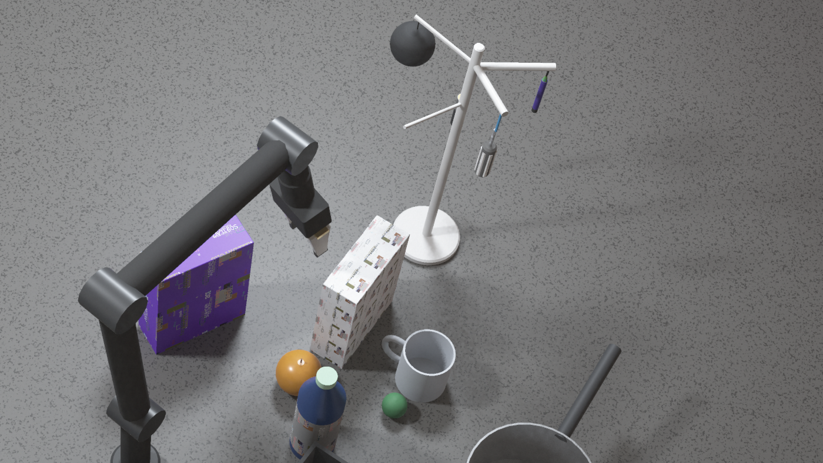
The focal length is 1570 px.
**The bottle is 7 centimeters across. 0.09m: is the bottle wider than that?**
No

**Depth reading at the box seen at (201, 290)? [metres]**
The camera is 2.4m from the box seen at (201, 290).

